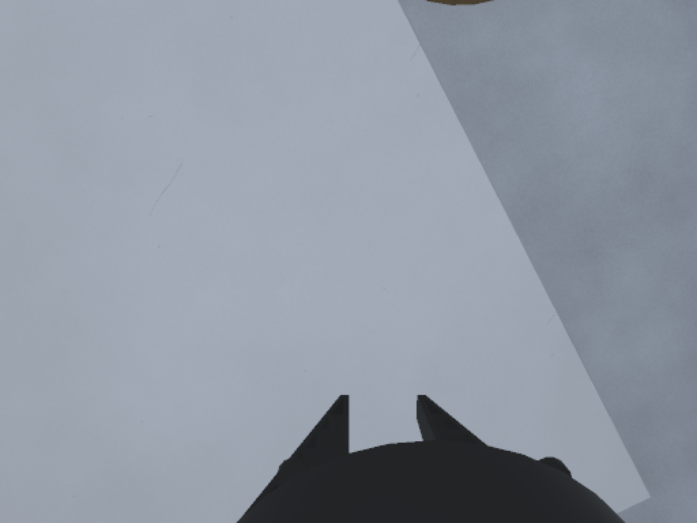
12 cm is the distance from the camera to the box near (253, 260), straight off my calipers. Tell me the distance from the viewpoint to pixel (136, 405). approx. 12.6 cm
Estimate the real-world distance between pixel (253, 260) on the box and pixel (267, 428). approx. 5.9 cm
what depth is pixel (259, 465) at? approx. 12.9 cm
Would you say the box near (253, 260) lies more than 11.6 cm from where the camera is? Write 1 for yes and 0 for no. 1
